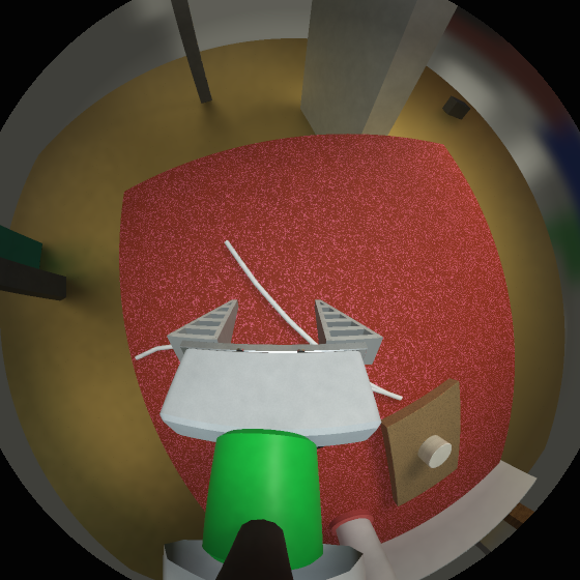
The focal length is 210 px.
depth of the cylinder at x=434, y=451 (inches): 7.4
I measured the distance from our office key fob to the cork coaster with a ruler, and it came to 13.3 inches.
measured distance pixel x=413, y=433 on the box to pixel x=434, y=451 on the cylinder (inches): 2
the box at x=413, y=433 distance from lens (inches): 8.8
